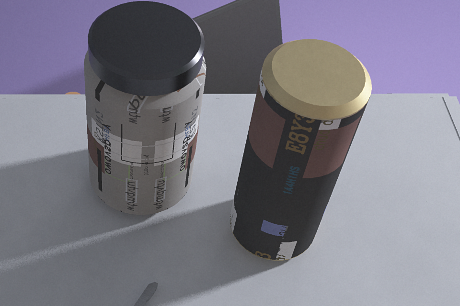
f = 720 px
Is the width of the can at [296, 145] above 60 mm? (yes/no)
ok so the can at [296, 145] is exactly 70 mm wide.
yes
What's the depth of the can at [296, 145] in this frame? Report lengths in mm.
463 mm
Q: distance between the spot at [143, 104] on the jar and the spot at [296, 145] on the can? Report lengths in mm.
107 mm
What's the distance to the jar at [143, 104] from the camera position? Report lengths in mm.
483 mm
